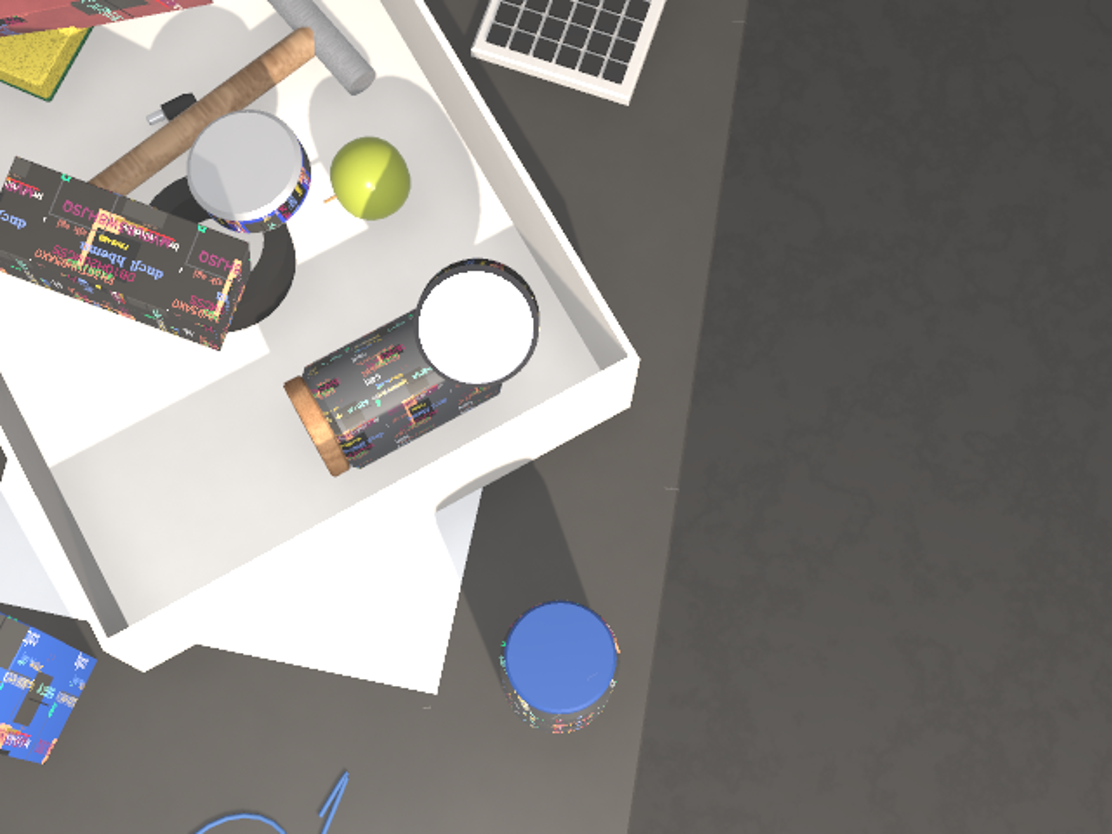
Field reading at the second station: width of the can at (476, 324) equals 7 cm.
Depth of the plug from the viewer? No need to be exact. approximately 110 cm
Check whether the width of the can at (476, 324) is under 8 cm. yes
